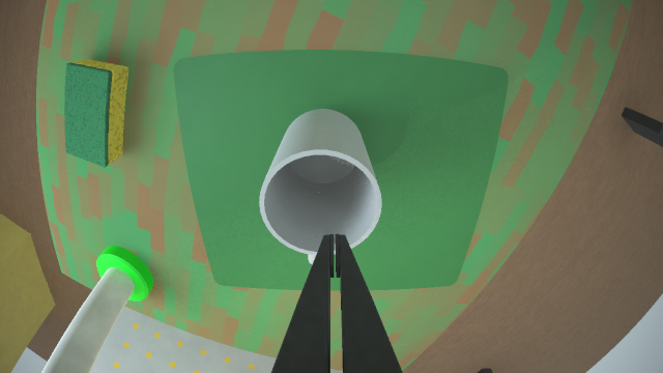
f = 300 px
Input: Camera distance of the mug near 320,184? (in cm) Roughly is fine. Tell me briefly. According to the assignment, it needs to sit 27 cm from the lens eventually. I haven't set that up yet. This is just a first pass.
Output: 28 cm or so.
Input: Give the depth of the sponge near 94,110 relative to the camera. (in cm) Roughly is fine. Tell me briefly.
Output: Roughly 21 cm from the viewpoint.
